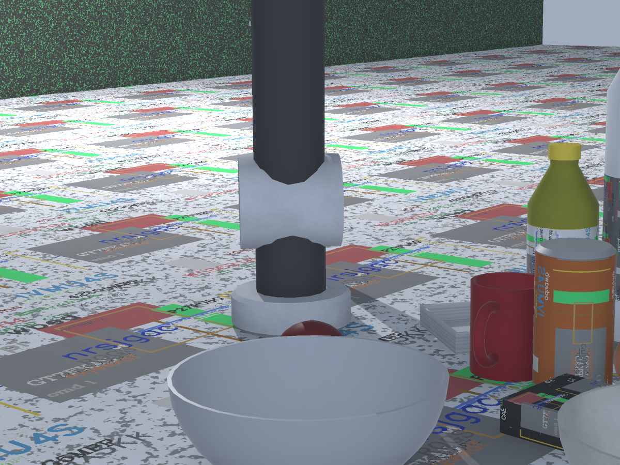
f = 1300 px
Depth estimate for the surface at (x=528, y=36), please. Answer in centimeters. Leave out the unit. 595.1
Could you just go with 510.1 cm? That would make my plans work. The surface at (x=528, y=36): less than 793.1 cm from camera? Yes
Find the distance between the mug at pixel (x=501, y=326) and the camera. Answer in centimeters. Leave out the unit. 110.4
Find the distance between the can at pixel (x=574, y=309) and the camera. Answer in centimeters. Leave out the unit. 105.1
